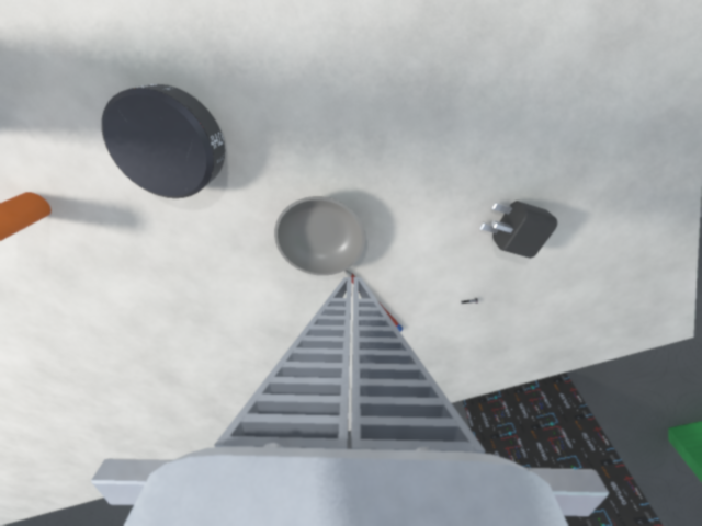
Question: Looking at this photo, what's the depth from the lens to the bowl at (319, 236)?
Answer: It's about 32.3 centimeters away.

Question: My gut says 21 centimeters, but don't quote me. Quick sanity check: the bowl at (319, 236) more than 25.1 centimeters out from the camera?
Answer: Yes

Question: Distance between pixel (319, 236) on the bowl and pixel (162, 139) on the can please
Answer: Looks like 15.4 centimeters.

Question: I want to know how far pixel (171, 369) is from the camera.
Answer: Close to 45.9 centimeters.

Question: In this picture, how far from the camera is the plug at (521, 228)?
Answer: The camera is 28.1 centimeters from the plug at (521, 228).

